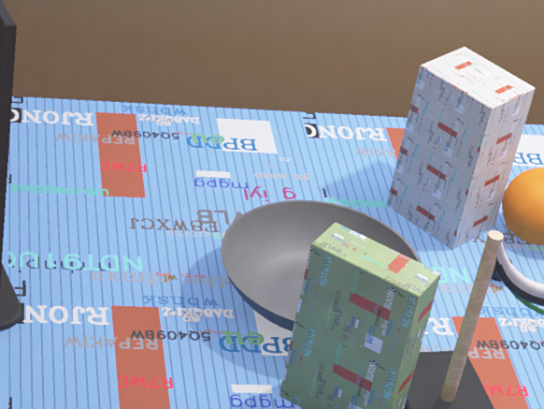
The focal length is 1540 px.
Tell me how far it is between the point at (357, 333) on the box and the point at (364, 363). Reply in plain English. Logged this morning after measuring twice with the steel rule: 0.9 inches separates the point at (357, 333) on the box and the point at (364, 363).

0.9 inches

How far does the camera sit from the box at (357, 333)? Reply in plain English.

Depth: 40.1 inches.

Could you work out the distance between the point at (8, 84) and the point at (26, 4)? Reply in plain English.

It comes to 24.3 inches.

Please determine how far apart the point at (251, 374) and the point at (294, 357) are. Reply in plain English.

Straight line: 2 inches.

